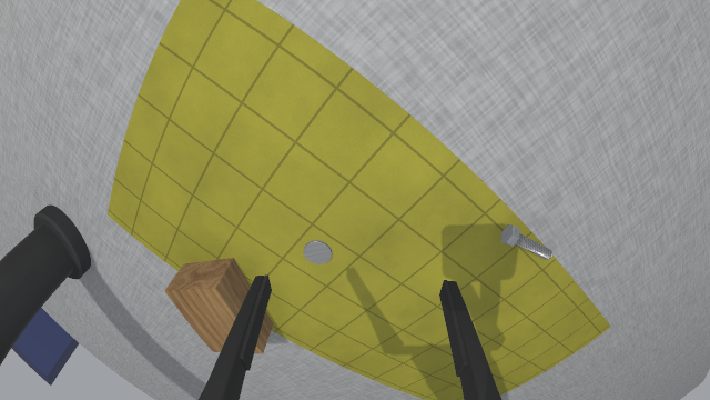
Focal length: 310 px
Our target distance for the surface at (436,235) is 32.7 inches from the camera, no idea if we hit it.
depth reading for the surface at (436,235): 7.7 inches
